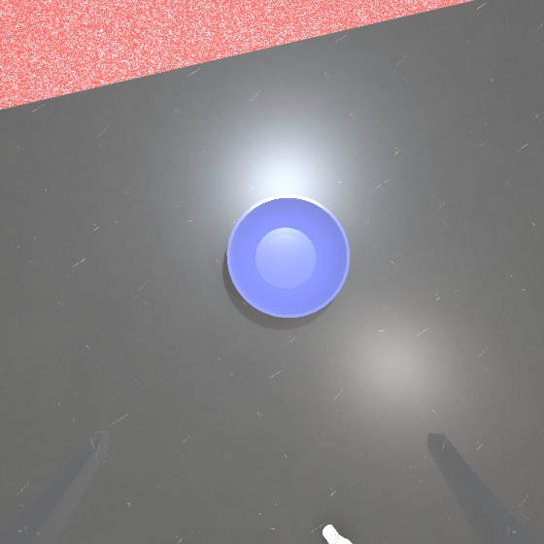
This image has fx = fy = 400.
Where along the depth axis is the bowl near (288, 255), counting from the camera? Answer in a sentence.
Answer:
The z-distance from the camera to the bowl near (288, 255) is 439mm.
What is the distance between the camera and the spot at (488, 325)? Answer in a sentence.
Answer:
Along the camera's viewing axis, the spot at (488, 325) is 455mm out.
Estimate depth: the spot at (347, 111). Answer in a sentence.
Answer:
The depth at the spot at (347, 111) is 453mm.
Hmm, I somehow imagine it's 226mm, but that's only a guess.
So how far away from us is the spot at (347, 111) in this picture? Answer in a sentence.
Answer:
Seen from the camera, the spot at (347, 111) lies at a depth of 453mm.
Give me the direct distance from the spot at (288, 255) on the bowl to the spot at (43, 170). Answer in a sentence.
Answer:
Going straight from the spot at (288, 255) on the bowl to the spot at (43, 170) covers 281mm.
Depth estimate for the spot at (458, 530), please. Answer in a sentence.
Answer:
The spot at (458, 530) sits 445mm from the camera.
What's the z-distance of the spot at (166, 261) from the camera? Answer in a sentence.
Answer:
The range from the camera to the spot at (166, 261) is 434mm.
